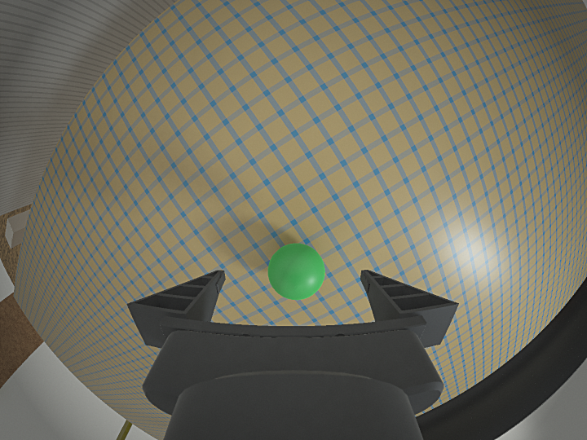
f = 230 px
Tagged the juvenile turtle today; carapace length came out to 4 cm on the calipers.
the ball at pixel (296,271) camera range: 15 cm
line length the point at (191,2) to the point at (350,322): 34 cm
